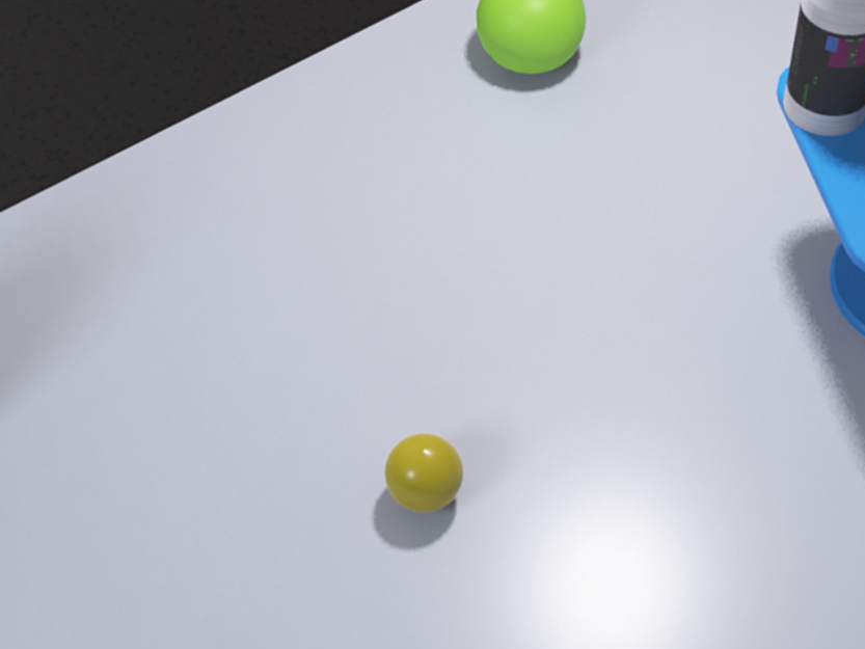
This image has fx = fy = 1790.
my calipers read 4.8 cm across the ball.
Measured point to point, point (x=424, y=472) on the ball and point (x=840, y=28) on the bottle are 36.7 cm apart.
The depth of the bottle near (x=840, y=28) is 106.8 cm.
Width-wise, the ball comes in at 4.8 cm.
